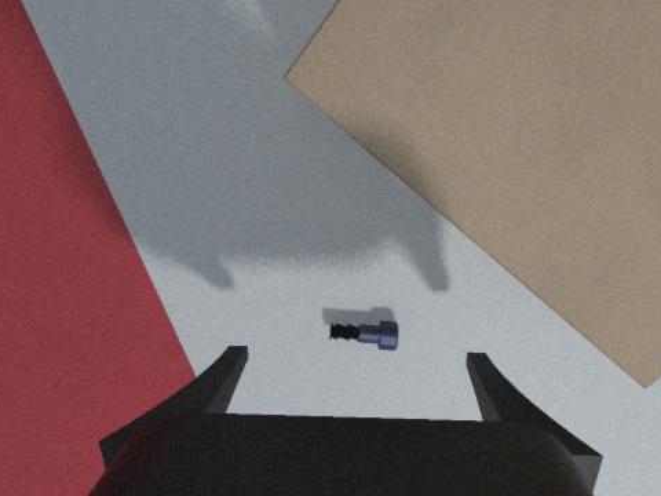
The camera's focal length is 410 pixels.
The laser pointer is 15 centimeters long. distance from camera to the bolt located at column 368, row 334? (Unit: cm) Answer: 17
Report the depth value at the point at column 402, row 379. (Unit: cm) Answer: 19
